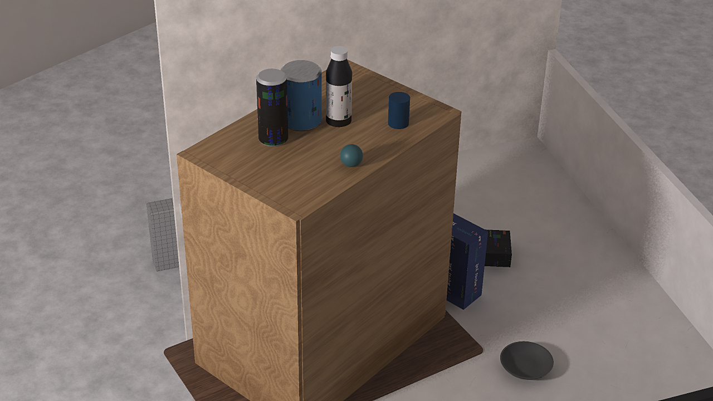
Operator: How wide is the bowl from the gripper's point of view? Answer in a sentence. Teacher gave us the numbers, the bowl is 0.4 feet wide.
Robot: It's 0.4 feet, as stated.
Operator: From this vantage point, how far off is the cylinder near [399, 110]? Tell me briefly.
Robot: Depth: 8.2 feet.
